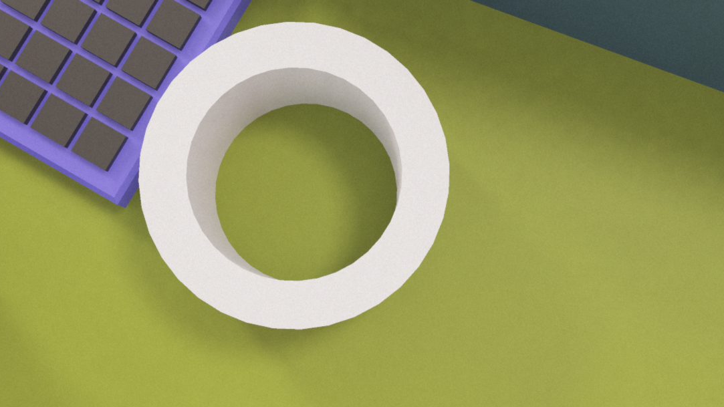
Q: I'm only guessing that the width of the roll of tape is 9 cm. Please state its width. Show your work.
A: Distance ≈ 25.4 cm
Edges: (139, 170), (448, 181)
Apparent size = √((448 − 139)² + (181 − 170)²) = 309 px
Focal length ≈ 720 px
Actual size = distance × apparent size / focal length = 25.4 × 309 / 720 = 10.9 cm
